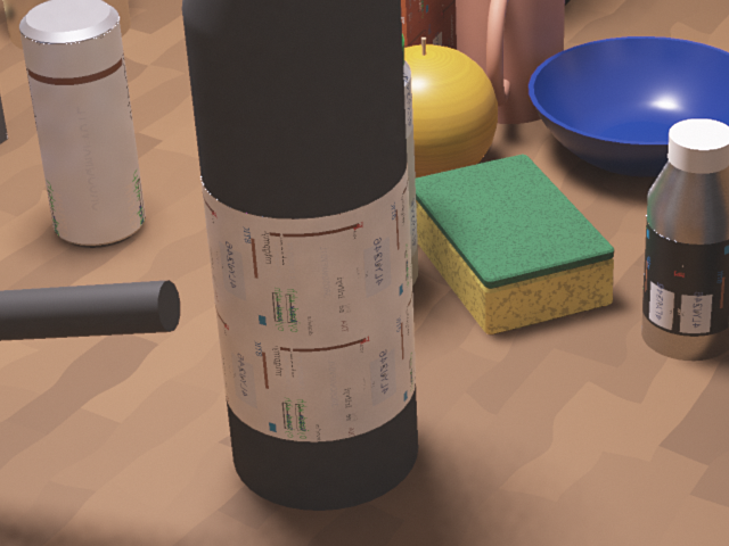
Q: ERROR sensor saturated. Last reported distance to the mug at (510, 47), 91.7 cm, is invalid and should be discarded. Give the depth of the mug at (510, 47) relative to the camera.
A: 106.3 cm
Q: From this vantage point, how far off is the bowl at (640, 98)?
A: 108.8 cm
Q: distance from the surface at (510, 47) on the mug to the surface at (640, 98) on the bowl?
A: 9.1 cm
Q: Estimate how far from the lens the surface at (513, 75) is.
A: 107.3 cm
